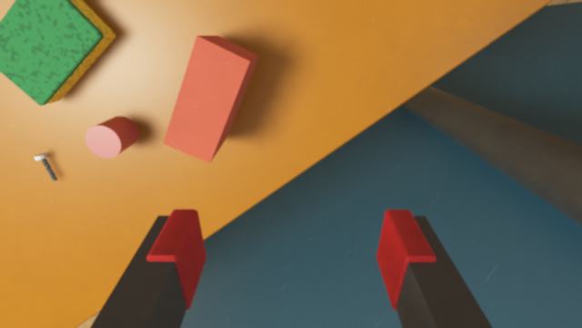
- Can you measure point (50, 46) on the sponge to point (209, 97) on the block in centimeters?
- Around 14.9 cm.
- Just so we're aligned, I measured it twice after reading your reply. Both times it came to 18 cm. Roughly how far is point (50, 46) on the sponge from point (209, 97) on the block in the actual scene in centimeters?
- 18 cm.
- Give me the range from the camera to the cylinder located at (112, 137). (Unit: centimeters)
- Around 32.7 cm.
